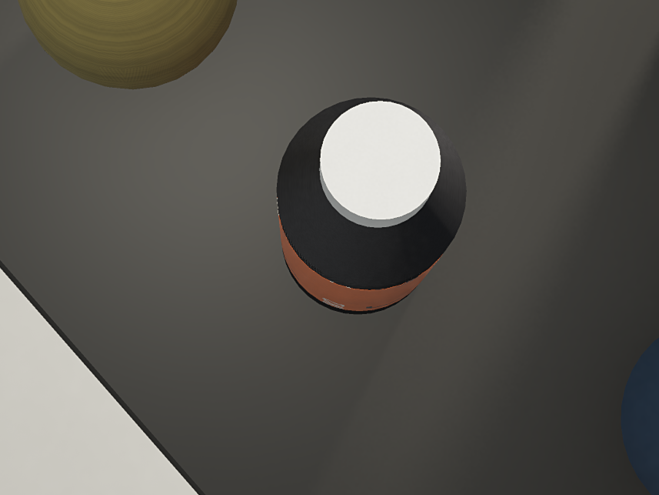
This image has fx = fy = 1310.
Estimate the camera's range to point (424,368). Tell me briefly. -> Close to 457mm.
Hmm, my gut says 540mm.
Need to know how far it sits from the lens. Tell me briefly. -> Looks like 457mm.
